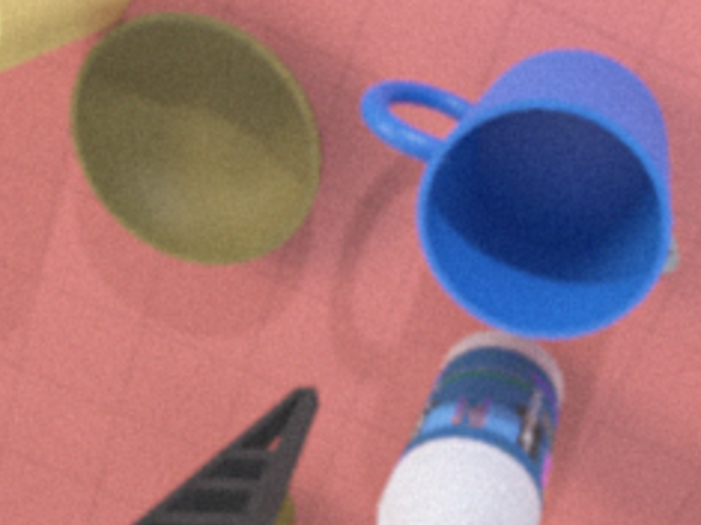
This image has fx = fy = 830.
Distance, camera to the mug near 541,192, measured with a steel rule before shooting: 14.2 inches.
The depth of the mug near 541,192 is 14.2 inches.
